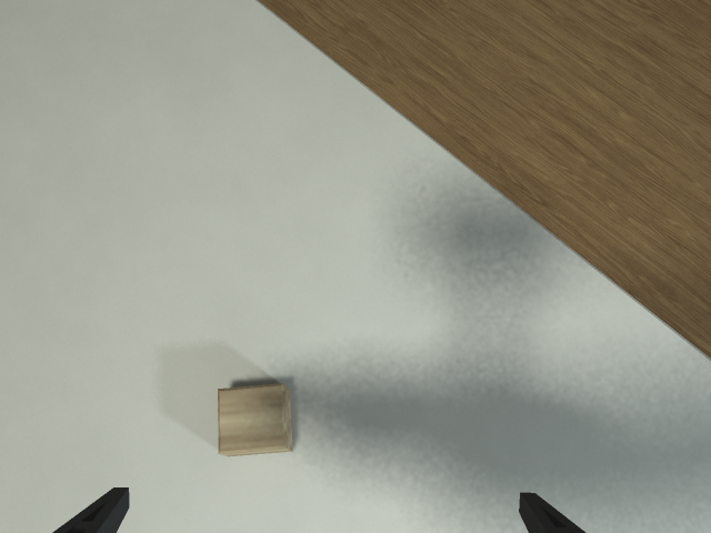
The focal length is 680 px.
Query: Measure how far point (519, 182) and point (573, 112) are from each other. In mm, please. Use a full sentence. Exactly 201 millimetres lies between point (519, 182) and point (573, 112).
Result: Measured in 3D, the distance from point (519, 182) to point (573, 112) is 201 millimetres.
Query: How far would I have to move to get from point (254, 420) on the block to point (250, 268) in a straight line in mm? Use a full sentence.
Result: A straight line from point (254, 420) on the block to point (250, 268) would be 105 millimetres long.
